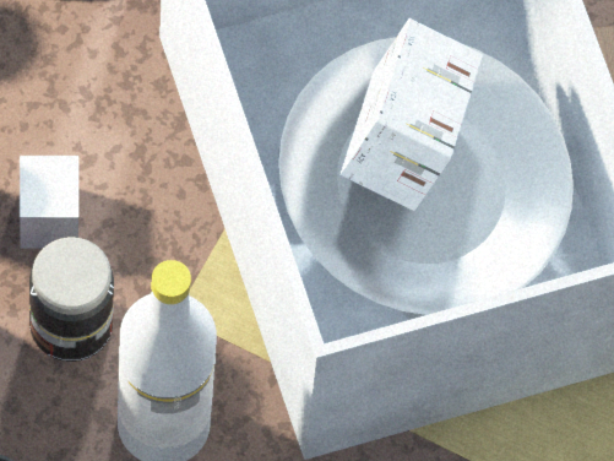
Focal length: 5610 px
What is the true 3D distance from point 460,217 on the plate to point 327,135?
Approx. 0.4 ft
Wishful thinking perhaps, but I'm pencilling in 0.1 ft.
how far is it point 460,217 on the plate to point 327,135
Approx. 0.4 ft
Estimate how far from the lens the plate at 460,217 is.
Approx. 15 ft
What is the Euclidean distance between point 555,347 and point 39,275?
Approx. 1.4 ft
